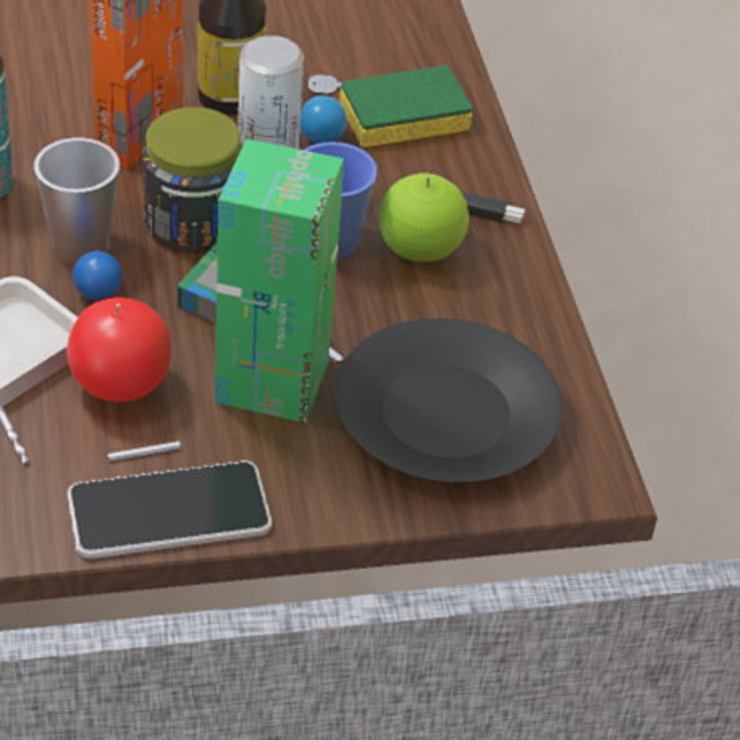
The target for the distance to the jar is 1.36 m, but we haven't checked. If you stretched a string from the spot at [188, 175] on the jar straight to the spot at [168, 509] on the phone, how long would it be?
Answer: The spot at [188, 175] on the jar and the spot at [168, 509] on the phone are 0.3 m apart.
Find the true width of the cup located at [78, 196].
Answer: Measured across, the cup located at [78, 196] comes to 0.06 m.
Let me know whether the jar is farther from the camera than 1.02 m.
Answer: Yep
